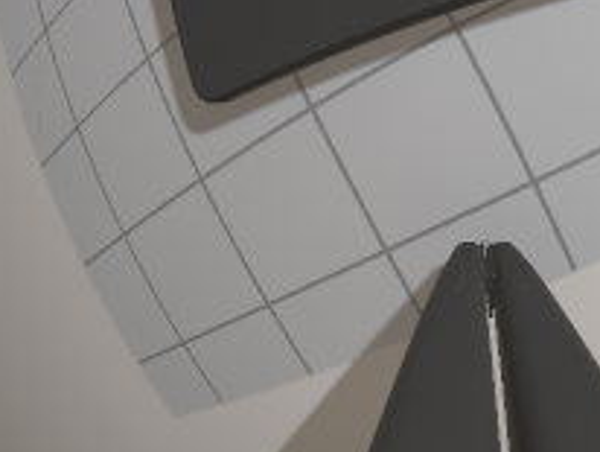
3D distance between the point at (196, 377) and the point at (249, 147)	104 millimetres
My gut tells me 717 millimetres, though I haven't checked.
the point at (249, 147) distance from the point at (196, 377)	104 millimetres
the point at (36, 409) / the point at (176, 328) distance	178 millimetres
